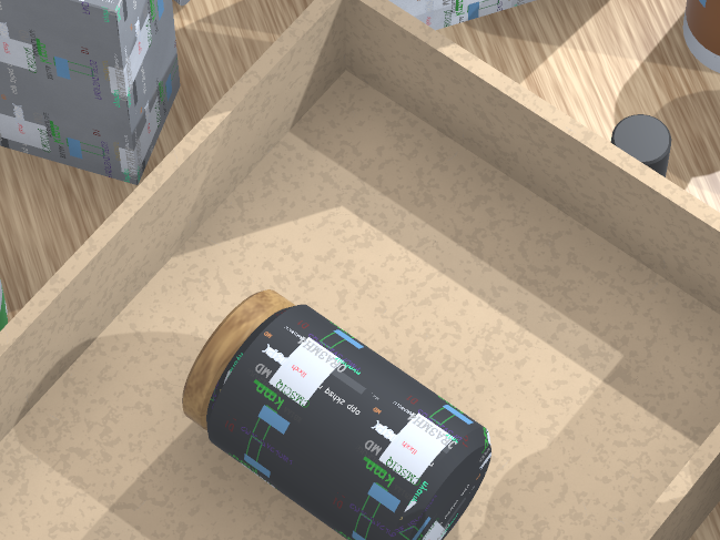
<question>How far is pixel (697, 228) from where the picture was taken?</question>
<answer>Approximately 1.46 m</answer>
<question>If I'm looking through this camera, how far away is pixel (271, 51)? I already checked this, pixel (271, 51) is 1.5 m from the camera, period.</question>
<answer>1.5 m</answer>
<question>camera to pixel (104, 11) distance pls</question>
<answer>Approximately 1.42 m</answer>
